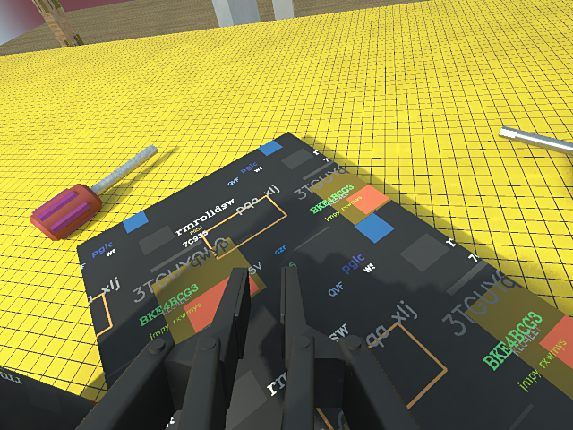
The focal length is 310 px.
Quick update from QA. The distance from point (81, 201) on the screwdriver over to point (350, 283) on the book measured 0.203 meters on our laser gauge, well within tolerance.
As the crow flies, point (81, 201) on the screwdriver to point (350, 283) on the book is 0.203 meters.
